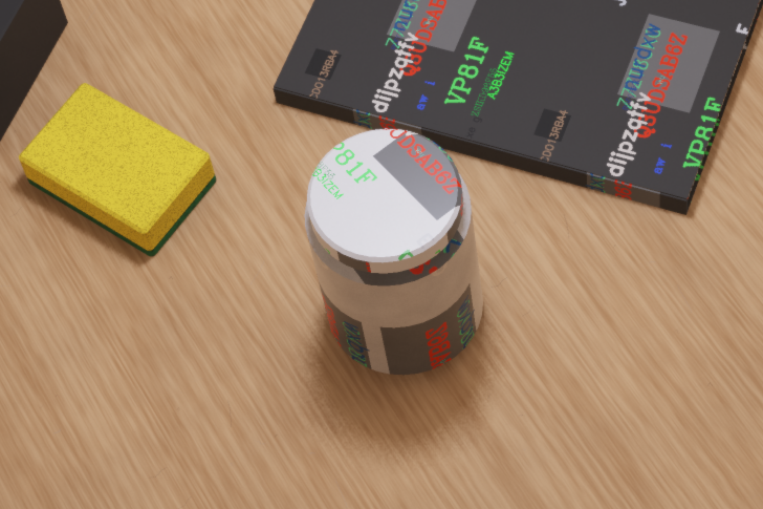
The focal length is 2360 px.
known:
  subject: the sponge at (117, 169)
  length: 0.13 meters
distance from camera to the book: 1.79 meters.
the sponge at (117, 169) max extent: 0.13 meters.
